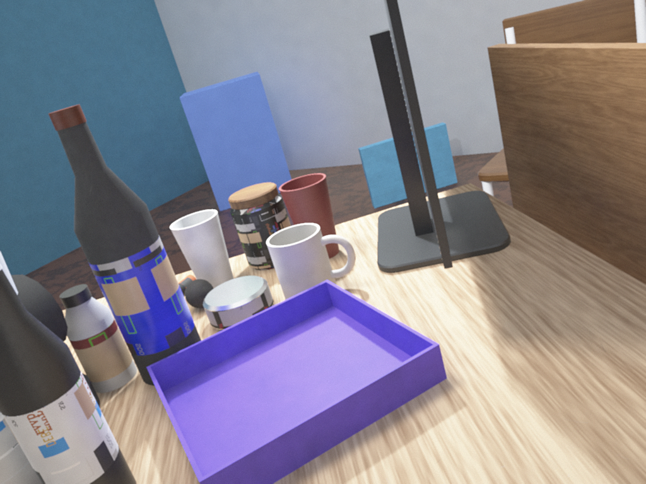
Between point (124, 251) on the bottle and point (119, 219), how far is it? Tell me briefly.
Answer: Roughly 33 millimetres in a straight line.
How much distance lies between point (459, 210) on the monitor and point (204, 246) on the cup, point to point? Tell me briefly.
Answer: ~369 millimetres
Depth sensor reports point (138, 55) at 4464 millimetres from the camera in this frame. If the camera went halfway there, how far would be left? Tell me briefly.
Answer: That comes to 2232 millimetres.
